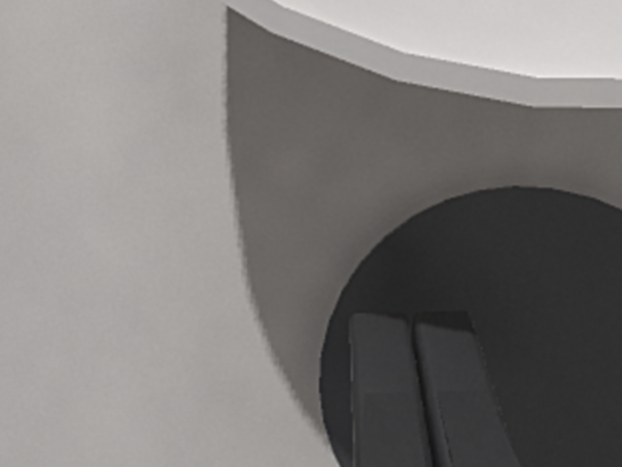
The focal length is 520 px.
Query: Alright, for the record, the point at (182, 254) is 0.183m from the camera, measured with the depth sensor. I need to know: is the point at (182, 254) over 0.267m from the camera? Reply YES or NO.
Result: NO
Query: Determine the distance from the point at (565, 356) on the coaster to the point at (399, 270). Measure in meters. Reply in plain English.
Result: Straight line: 0.058m.
